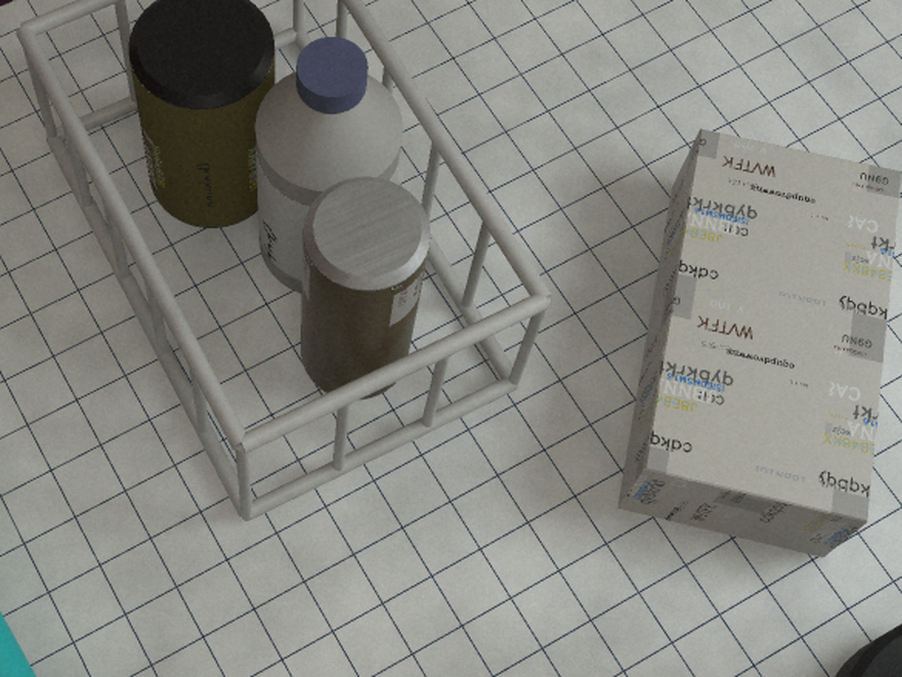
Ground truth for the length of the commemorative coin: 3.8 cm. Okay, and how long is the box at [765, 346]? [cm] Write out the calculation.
Depth ~ 70.0 cm
Opposite edges: (738, 535), (804, 152)
Apparent size = sqrt((804 - 738)**2 + (535 - 152)**2) = 389 px
Focal length ~ 1490 px
Real size = depth * apparent size / focal length = 70.0 * 389 / 1490 = 18.3 cm
